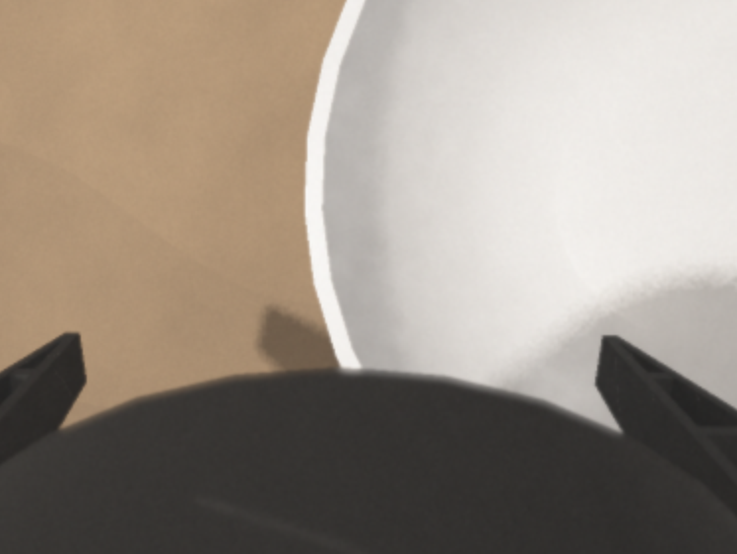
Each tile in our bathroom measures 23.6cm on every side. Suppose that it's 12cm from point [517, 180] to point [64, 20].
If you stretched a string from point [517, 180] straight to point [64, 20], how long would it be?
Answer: 12cm
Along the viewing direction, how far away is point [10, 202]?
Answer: 17.1cm
